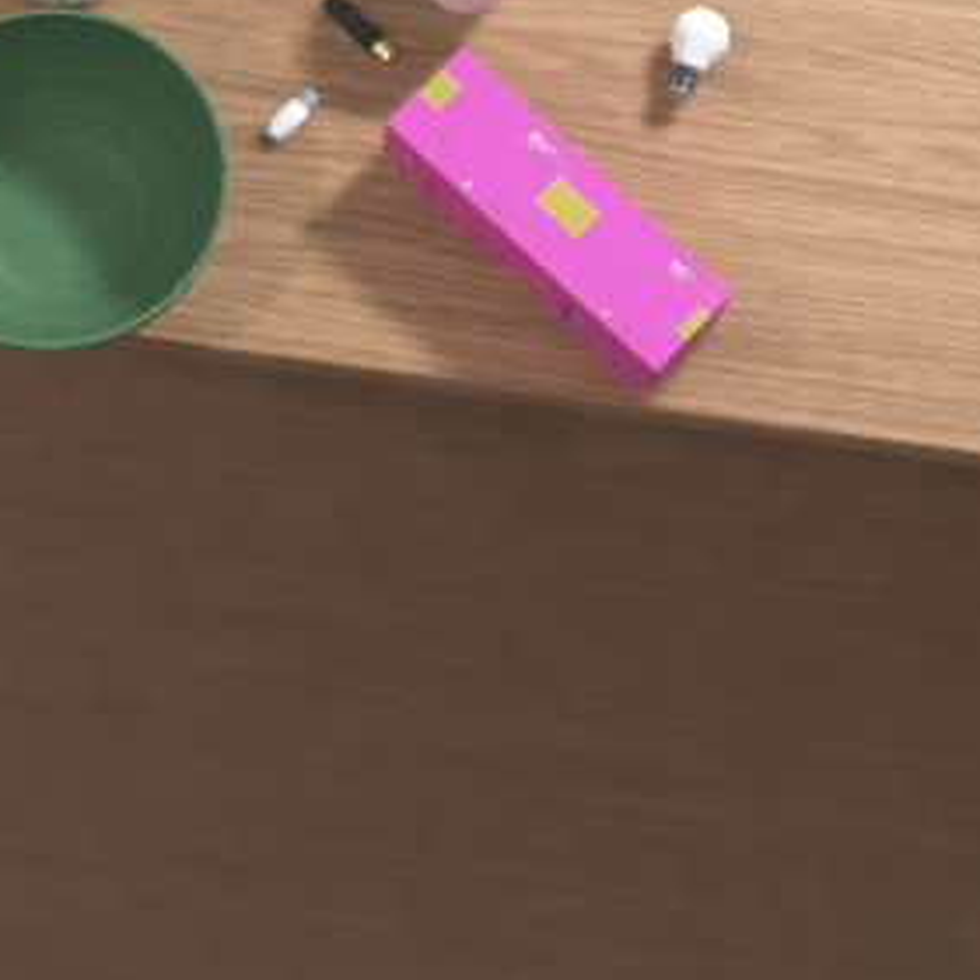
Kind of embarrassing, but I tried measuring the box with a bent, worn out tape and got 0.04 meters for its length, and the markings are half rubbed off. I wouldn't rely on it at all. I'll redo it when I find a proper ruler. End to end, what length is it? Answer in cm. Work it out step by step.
Depth ~ 155.0 cm
Opposite edges: (417, 96), (689, 348)
Apparent size = sqrt((689 - 417)**2 + (348 - 96)**2) = 371 px
Focal length ~ 2820 px
Physical size = depth * apparent size / focal length = 155.0 * 371 / 2820 = 20.4 cm
